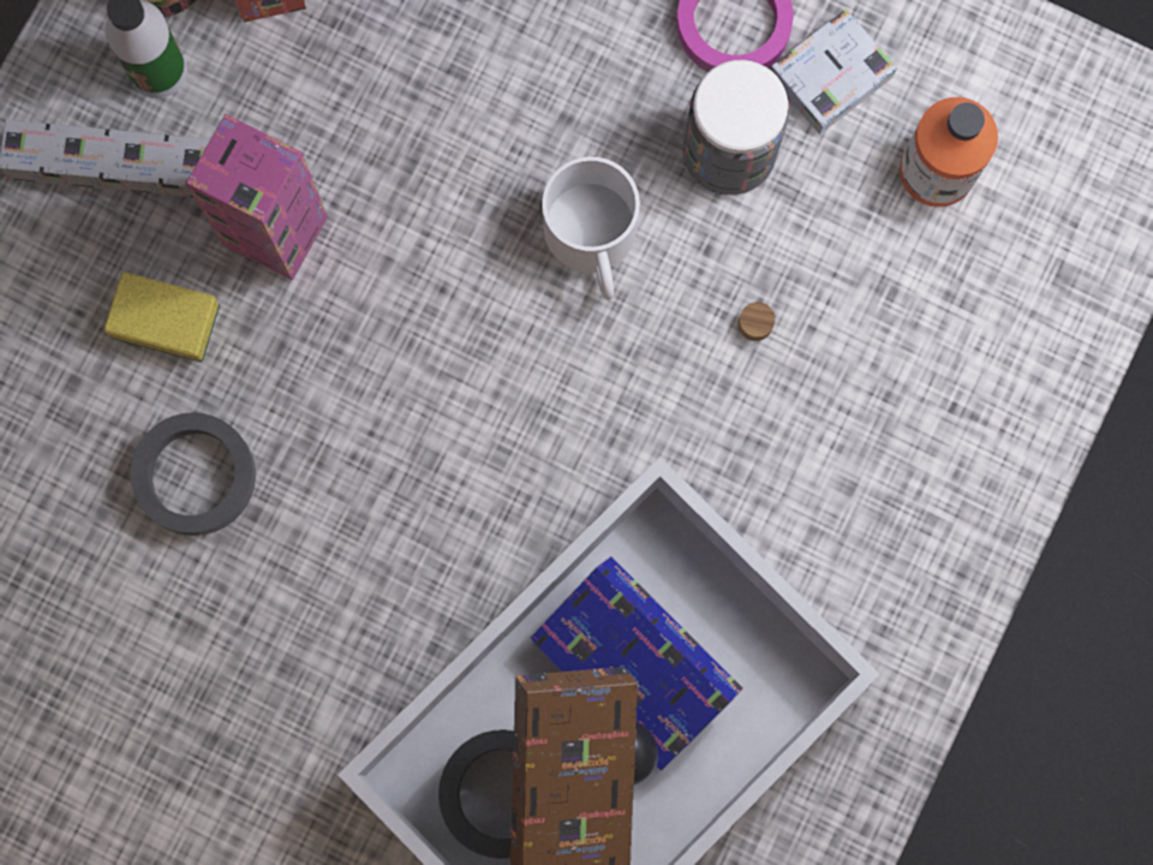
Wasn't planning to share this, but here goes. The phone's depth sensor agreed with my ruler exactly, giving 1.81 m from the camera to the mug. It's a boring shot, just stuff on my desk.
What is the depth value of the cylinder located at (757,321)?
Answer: About 1.78 m.
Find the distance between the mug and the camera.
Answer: 1.81 m.
